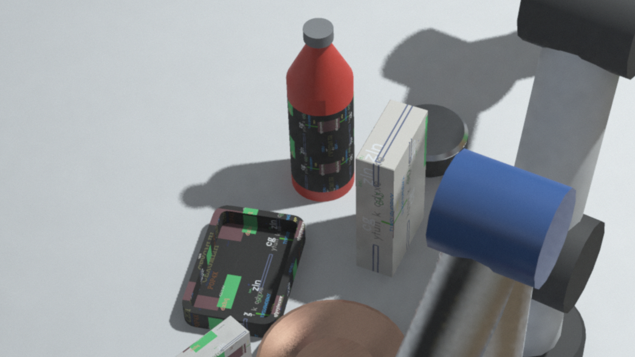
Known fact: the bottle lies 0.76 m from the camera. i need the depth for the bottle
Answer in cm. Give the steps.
Depth: about 76.0 cm, as given
There's nothing to calculate: the depth is 76.0 cm.
